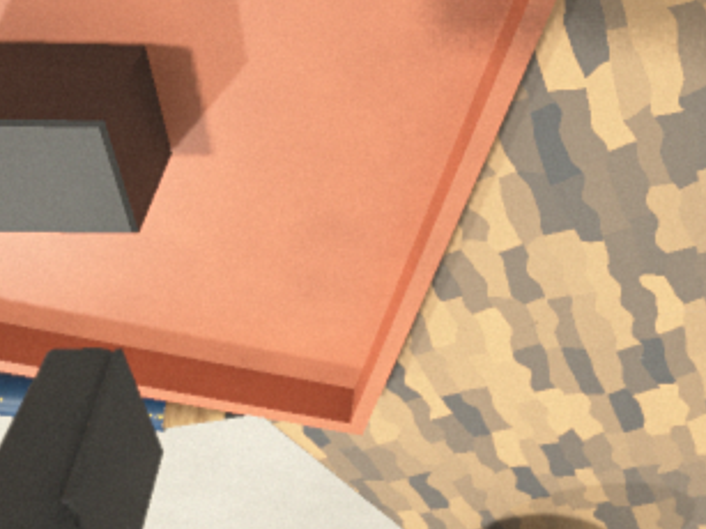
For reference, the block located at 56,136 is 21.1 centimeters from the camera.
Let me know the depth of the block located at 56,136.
Using the given value, 21.1 centimeters.
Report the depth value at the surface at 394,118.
The camera is 24.2 centimeters from the surface at 394,118.
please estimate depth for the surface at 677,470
The depth is 36.9 centimeters.
